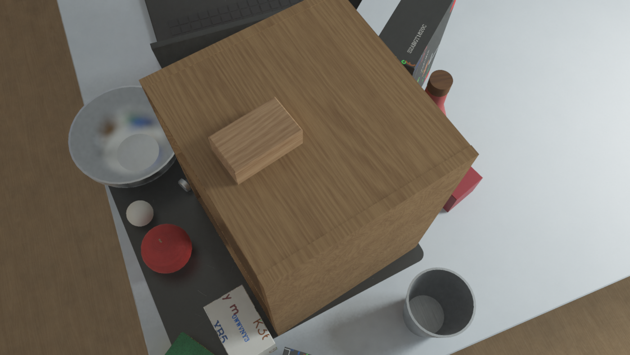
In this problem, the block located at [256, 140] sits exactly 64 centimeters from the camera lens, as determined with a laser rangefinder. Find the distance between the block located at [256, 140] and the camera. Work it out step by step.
Distance from the camera = 64.0 cm (from the question)
Answer: 64.0 cm
